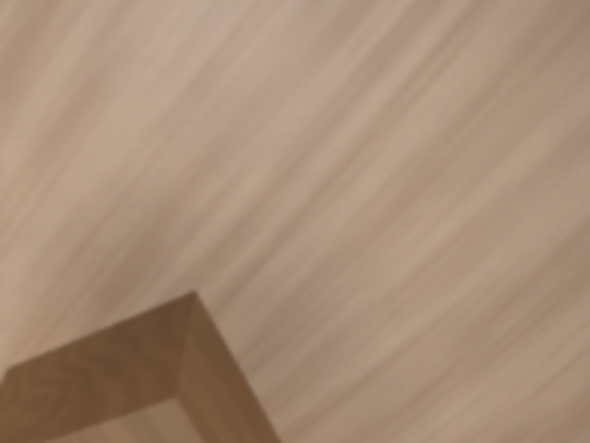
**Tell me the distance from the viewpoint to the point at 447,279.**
155 millimetres

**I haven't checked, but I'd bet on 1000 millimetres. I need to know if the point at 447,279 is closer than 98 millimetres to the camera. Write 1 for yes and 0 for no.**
0

